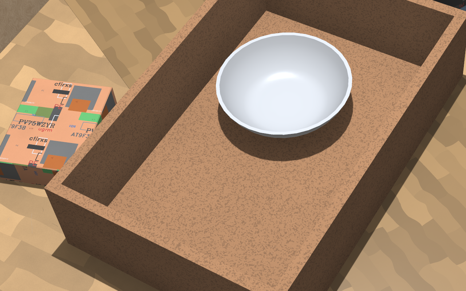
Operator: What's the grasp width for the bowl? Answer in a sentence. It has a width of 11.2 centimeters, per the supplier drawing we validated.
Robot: The width across the bowl works out to 11.2 centimeters.
